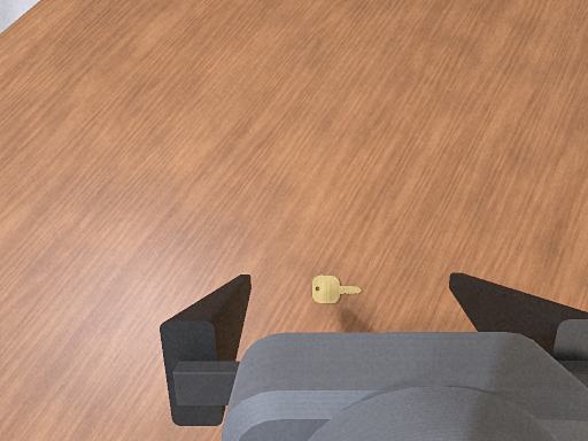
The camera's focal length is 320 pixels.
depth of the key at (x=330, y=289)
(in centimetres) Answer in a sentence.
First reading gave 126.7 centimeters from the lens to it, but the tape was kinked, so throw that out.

It's about 28.2 cm away.

